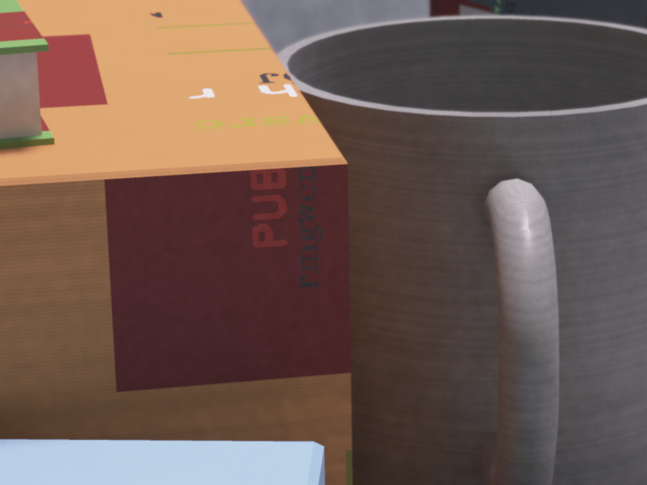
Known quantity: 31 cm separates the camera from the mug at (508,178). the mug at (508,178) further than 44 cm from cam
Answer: No.
